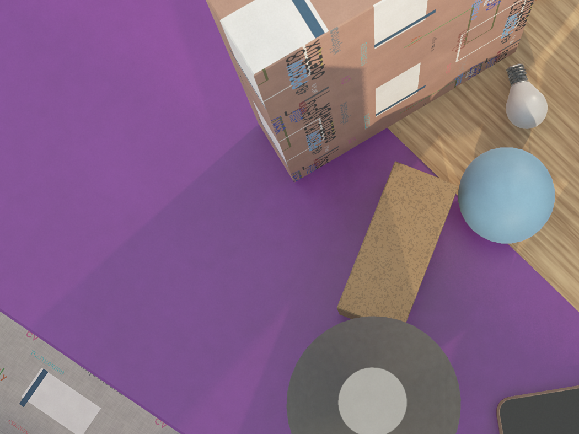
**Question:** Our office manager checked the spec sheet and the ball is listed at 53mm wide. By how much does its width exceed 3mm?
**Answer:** 50mm

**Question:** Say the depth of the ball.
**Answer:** about 633mm

